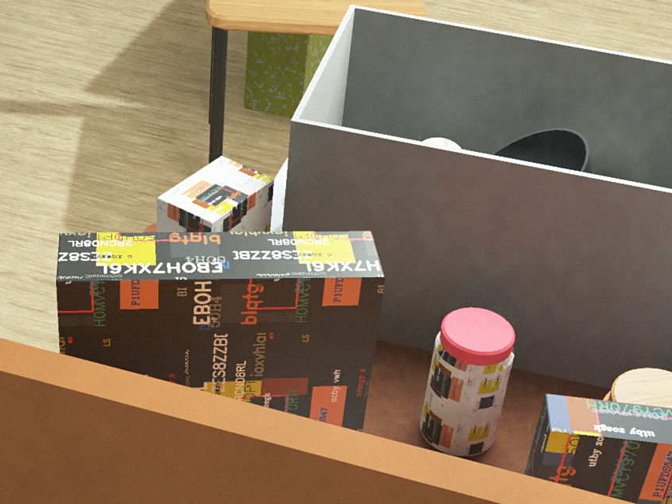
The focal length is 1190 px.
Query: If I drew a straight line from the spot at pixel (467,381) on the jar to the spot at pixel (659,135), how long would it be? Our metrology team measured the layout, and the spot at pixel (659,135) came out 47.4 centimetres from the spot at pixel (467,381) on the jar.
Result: 47.4 centimetres
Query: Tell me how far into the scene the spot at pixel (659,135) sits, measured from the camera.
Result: 139.4 centimetres
